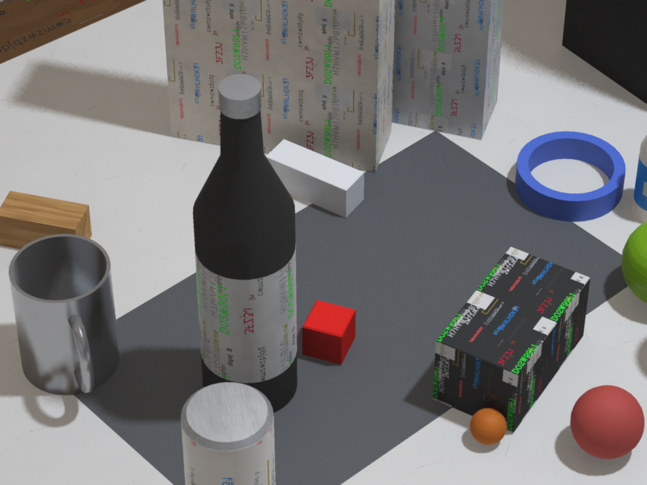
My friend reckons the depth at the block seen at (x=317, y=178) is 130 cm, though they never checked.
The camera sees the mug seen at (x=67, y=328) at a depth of 157 cm.
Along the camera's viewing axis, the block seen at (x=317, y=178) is 176 cm out.
